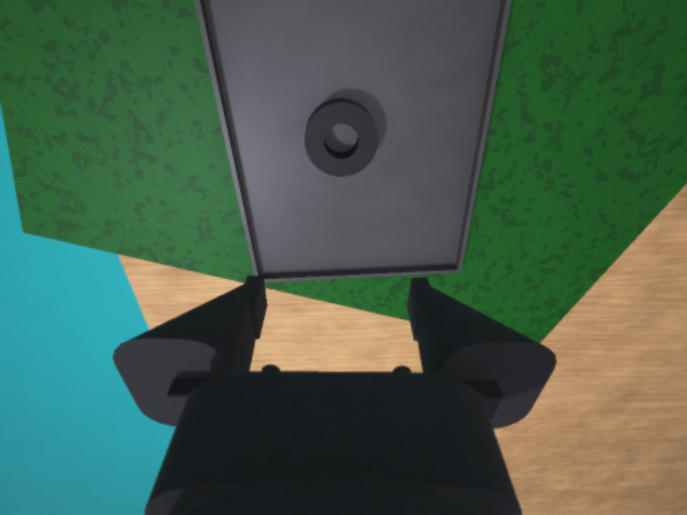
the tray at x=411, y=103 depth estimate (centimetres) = 33.8
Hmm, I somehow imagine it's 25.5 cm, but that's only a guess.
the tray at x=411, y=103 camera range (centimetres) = 33.8
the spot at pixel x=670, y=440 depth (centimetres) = 71.2
